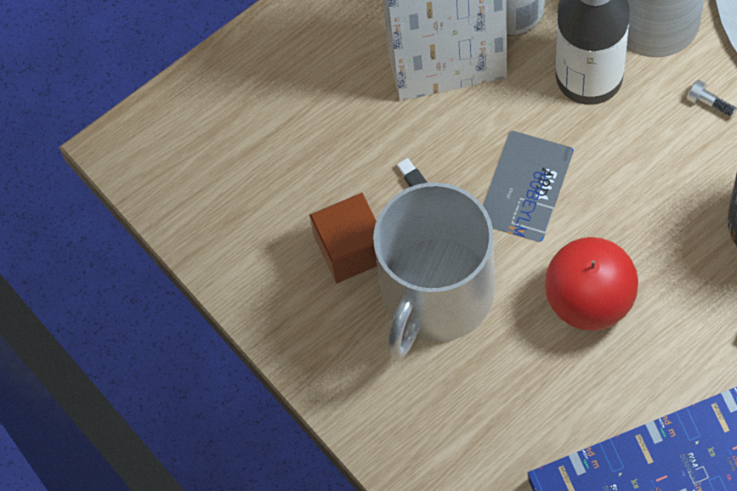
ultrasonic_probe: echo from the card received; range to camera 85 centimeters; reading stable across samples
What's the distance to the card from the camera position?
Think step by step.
Depth ≈ 85.0 cm, as given
There's nothing to calculate: the depth is 85.0 cm.
